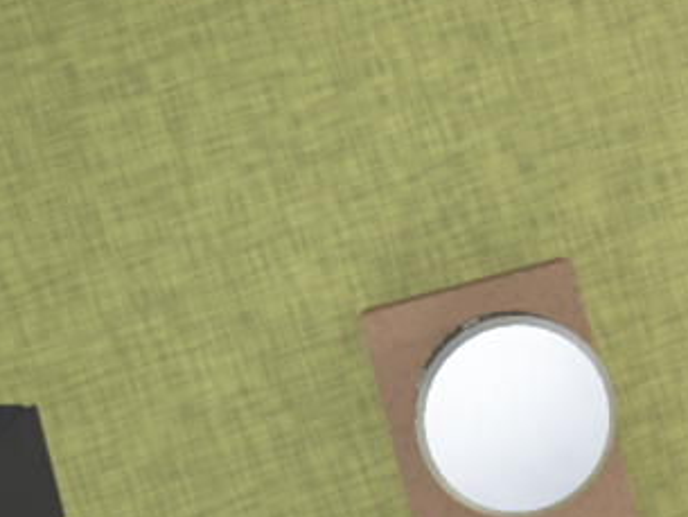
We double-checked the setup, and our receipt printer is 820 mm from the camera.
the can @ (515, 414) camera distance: 328 mm
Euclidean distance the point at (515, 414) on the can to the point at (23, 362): 246 mm
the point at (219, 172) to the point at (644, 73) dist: 222 mm
